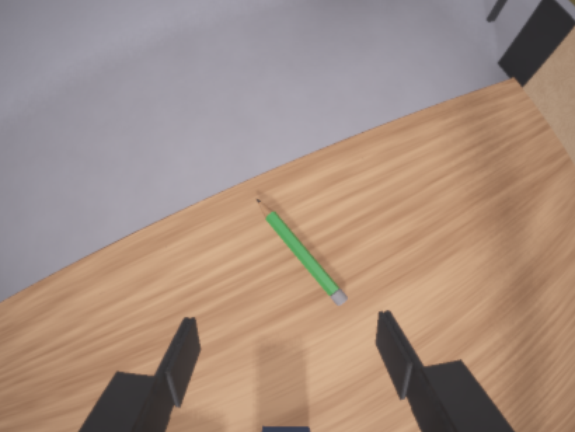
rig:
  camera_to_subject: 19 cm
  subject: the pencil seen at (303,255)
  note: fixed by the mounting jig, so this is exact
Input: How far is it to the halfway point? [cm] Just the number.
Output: 9.5
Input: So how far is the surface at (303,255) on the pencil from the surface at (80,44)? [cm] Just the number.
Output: 178.8
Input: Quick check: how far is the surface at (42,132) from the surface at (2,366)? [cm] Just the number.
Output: 135.9
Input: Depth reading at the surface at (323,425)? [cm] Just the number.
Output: 16.5
